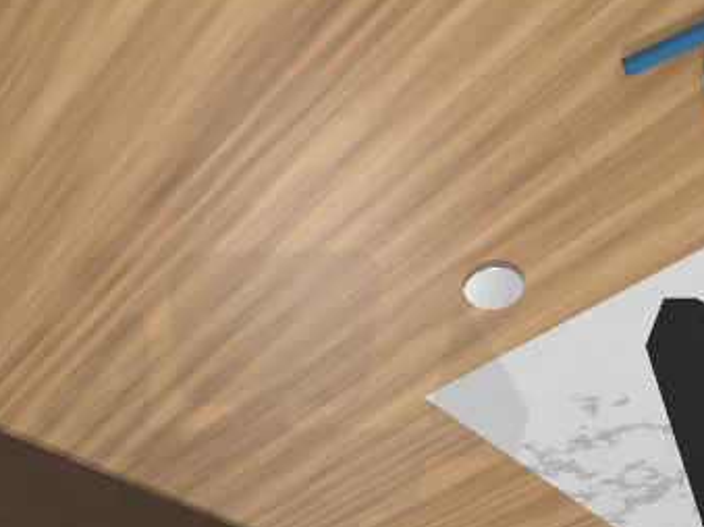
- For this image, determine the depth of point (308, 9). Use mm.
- about 177 millimeters
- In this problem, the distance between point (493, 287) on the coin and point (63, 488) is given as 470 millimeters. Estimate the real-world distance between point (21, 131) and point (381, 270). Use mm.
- about 122 millimeters
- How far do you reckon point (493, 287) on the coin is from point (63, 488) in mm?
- 470 millimeters
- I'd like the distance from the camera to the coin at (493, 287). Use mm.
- about 240 millimeters
